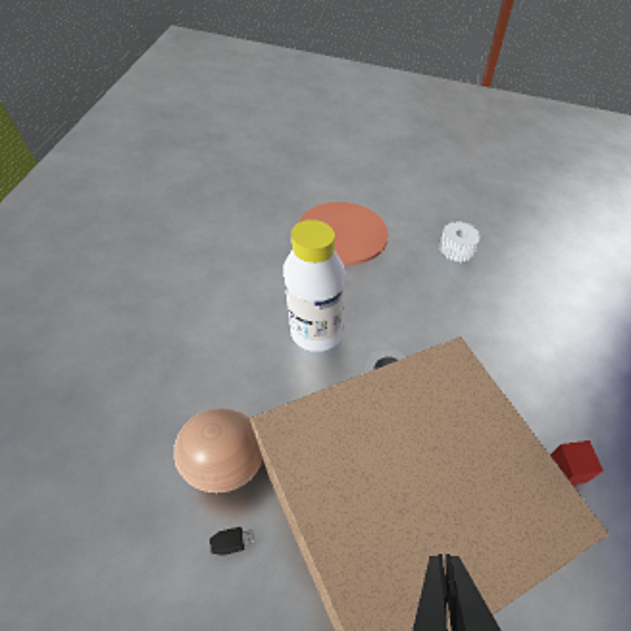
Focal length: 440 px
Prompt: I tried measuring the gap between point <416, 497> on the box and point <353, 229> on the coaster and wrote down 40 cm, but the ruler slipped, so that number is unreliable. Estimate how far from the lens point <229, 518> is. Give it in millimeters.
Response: 302 mm

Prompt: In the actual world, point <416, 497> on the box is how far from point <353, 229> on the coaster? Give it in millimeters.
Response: 335 mm

